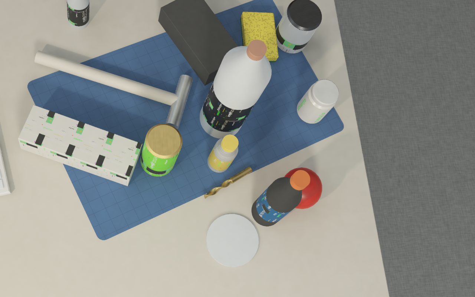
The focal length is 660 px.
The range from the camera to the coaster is 1.27 m.
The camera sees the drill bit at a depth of 1.3 m.
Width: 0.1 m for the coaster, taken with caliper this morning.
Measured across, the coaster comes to 0.1 m.
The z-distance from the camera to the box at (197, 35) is 1.32 m.
